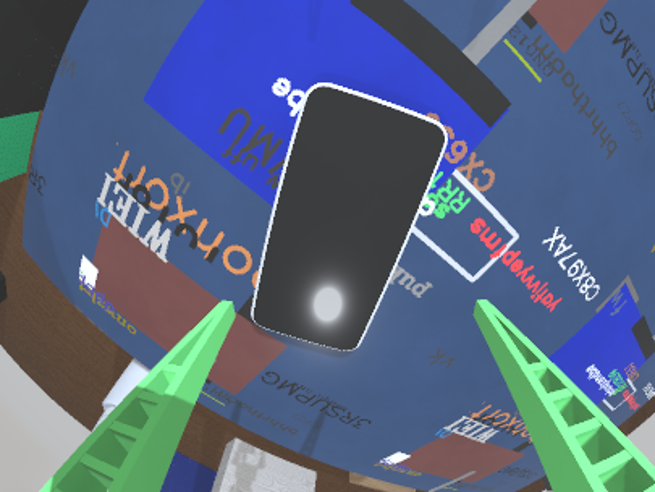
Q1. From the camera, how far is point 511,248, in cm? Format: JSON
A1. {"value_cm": 17.4}

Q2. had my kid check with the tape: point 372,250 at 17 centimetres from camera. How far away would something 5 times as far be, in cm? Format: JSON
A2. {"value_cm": 85}

